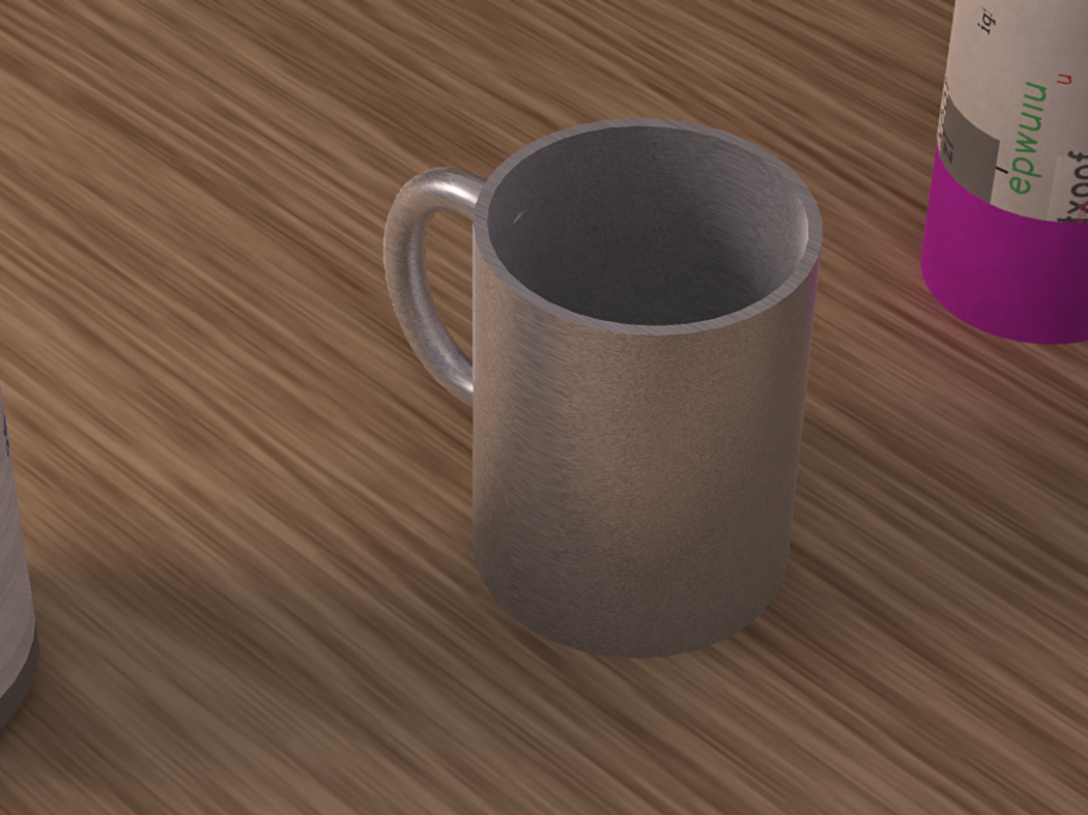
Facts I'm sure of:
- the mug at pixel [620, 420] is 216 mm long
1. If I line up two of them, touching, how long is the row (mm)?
That would be 432 mm.
